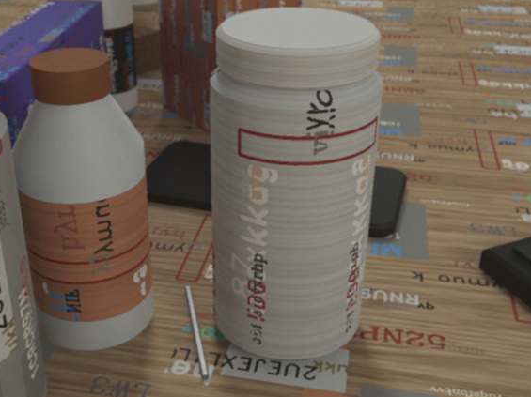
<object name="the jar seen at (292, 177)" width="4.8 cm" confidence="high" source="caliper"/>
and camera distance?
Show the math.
True span = 4.8 cm (given)
Opposite edges: (211, 184), (372, 184)
Apparent span = 372 - 211 = 161 px
Focal length ≈ 730 px
Distance from the camera = focal length × true span / apparent span = 730 × 4.8 / 161 = 21.8 cm
